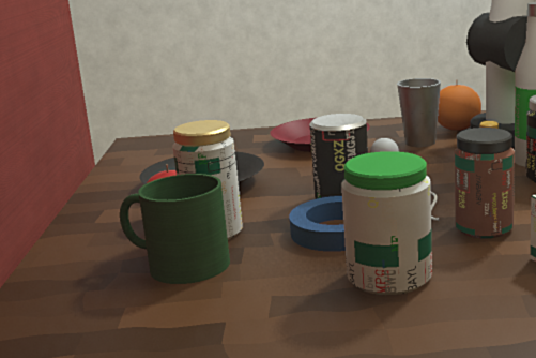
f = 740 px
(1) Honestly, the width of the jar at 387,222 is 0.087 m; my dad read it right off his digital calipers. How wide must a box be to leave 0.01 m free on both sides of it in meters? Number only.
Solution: 0.107
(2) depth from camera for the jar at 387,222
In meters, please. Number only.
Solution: 0.734
